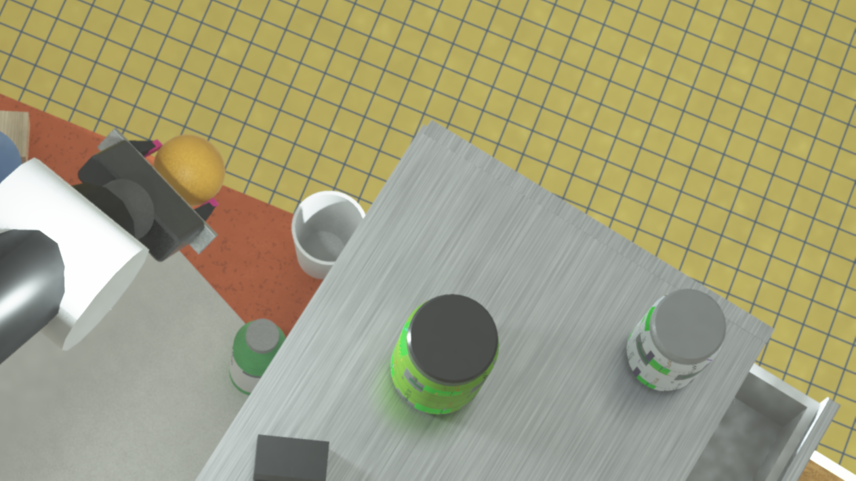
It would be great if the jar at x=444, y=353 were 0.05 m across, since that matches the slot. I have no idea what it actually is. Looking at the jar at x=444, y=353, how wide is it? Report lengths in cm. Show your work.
Distance from the camera ≈ 209.4 cm
Edge pixels: (401, 332), (488, 375)
Size in pixels = sqrt((488 - 401)^2 + (375 - 332)^2) = 97 px
Focal length ≈ 2810 px
Actual size = distance from the camera * size in pixels / focal length = 209.4 * 97 / 2810 = 7.2 cm
